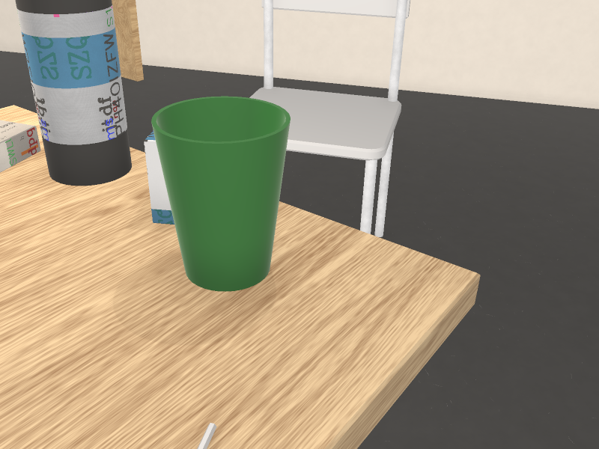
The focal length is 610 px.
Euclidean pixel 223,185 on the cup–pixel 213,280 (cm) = 8
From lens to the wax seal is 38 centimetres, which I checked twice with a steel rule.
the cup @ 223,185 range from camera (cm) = 37
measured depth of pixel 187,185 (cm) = 37
